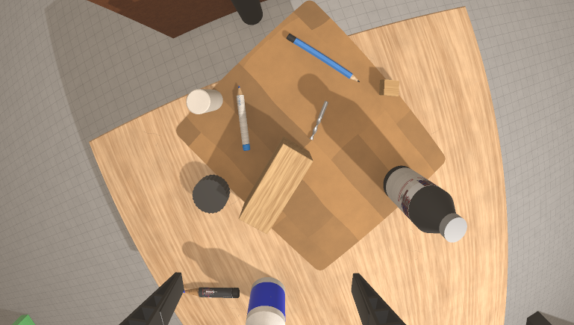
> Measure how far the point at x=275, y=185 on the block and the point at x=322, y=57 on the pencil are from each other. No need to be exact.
0.19 m.
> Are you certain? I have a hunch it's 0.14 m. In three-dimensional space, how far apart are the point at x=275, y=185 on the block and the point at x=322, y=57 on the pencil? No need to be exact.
0.19 m.
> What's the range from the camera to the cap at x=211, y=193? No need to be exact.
0.45 m.
